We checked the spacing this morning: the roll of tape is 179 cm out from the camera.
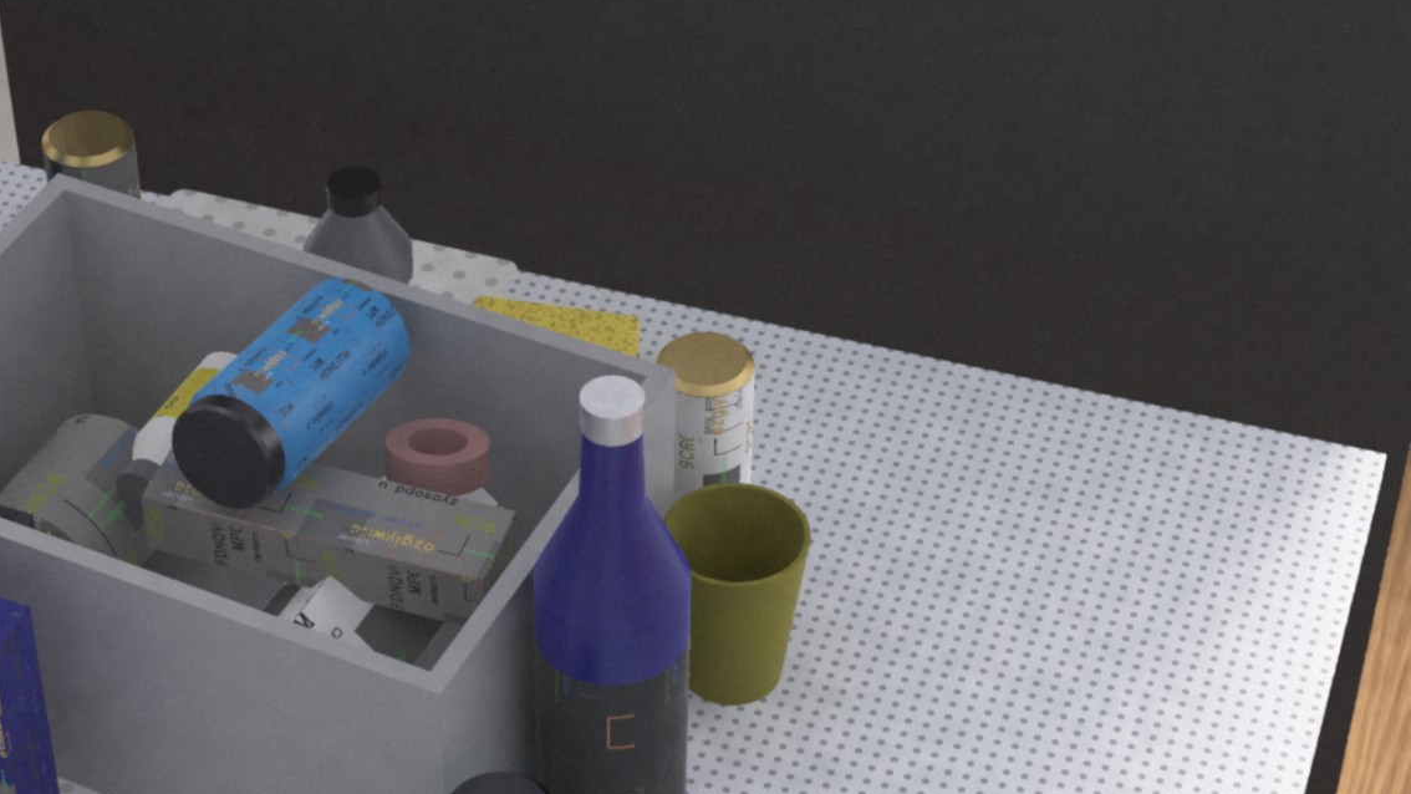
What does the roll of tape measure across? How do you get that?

Distance from the camera ≈ 179.0 cm (given)
Edge pixels: (385, 454), (488, 459)
Size in the image = √((488 - 385)² + (459 - 454)²) = 103 px
Focal length ≈ 3450 px
Physical size = distance from the camera · size in the image / focal length = 179.0 · 103 / 3450 = 5.3 cm
